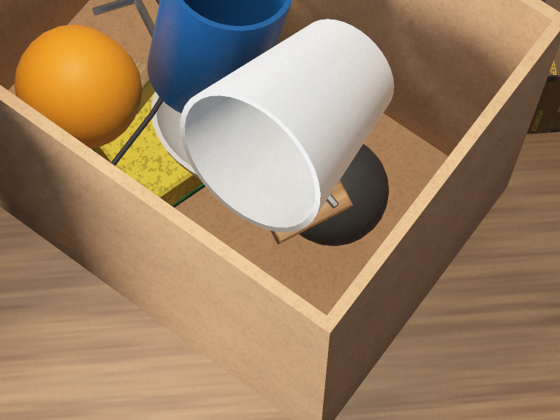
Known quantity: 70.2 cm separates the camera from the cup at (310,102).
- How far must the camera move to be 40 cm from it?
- 30.2 cm.
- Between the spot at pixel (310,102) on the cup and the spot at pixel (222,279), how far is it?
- 9.5 cm.
